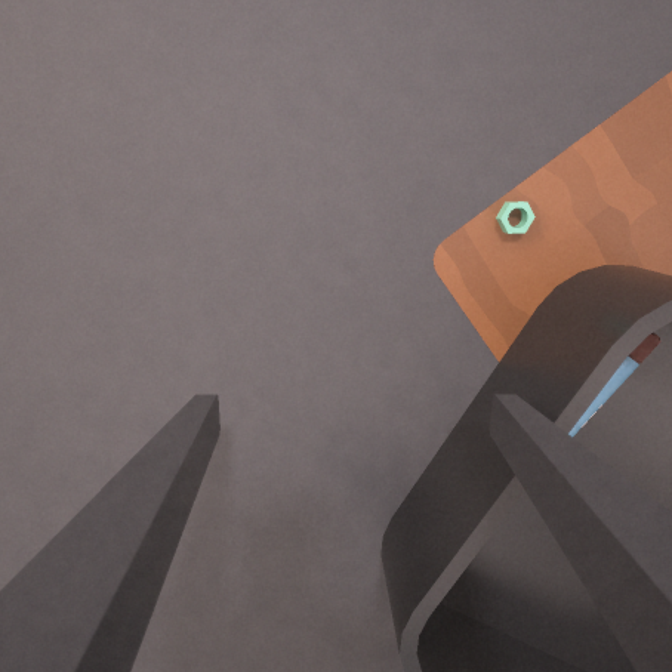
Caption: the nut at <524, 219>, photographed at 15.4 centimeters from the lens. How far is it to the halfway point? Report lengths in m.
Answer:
0.077m
